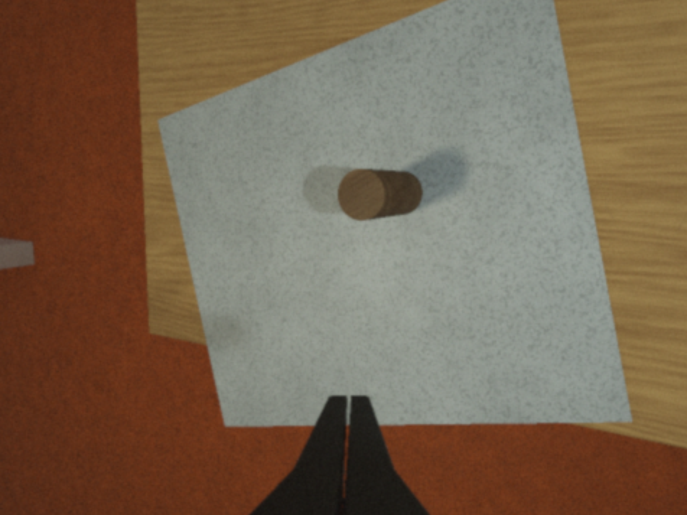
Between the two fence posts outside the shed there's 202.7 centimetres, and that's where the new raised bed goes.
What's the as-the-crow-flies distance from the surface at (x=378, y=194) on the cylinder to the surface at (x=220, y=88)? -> Approx. 25 centimetres.
